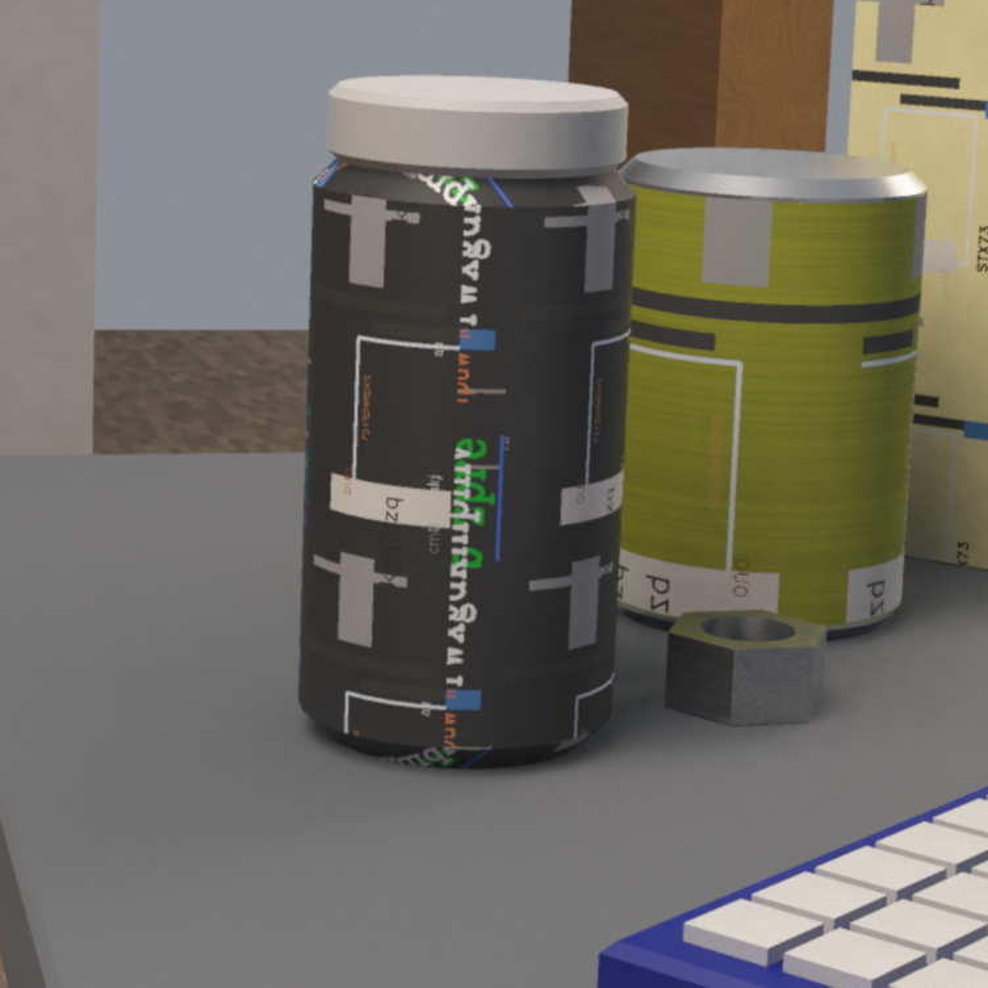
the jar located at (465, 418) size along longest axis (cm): 13.9
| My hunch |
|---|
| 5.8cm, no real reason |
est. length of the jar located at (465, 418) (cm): 13.9
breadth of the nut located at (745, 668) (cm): 3.4
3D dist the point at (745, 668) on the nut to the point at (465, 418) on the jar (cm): 9.7
